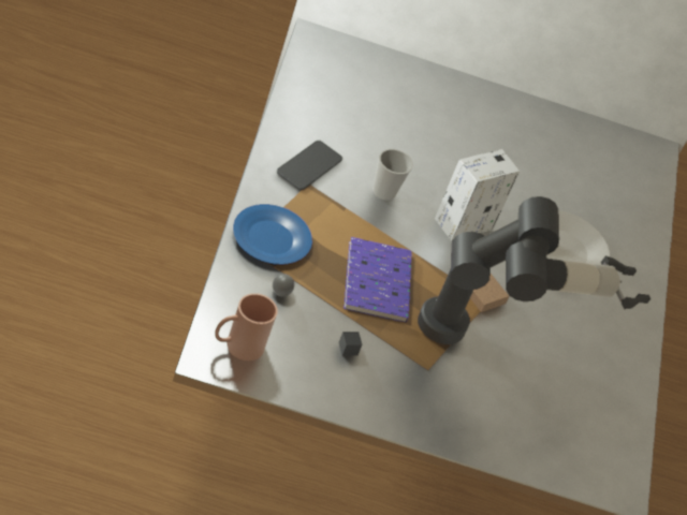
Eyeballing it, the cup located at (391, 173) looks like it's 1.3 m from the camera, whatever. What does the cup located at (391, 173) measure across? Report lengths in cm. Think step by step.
Distance from the camera ≈ 364.9 cm
Opposite edges: (377, 166), (403, 182)
Size in pixels = sqrt((403 - 377)^2 + (182 - 166)^2) = 31 px
Focal length ≈ 1830 px
Real size = distance from the camera * size in pixels / focal length = 364.9 * 31 / 1830 = 6.2 cm
